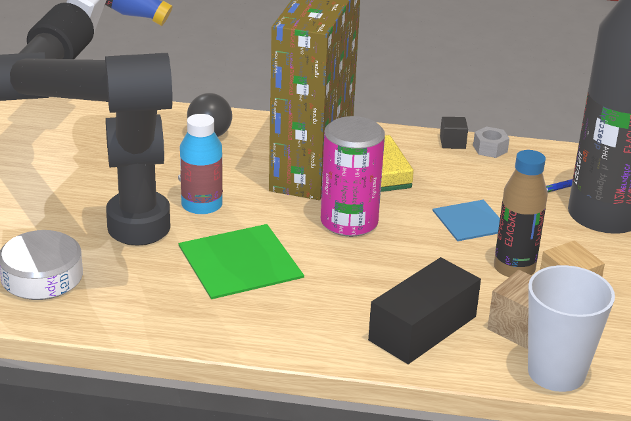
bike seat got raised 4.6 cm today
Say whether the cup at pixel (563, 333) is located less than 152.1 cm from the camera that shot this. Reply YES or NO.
YES.
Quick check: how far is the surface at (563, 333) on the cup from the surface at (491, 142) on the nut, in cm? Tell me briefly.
Approximately 45 cm.
